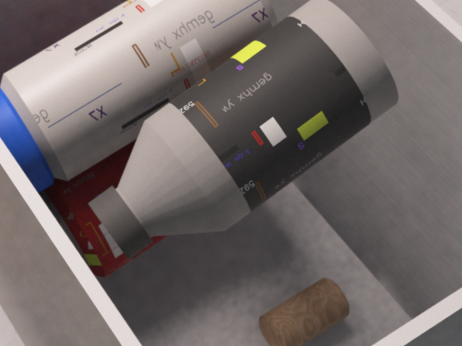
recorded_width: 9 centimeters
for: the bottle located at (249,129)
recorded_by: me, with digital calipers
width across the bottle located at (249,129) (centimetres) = 9
